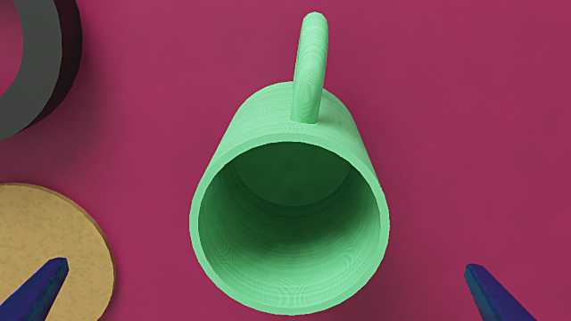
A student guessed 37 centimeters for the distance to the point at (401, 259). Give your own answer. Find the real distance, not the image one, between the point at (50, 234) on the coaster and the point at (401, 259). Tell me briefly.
Roughly 19.6 centimeters in a straight line.
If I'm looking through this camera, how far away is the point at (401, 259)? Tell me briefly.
About 29.8 centimeters from the camera.
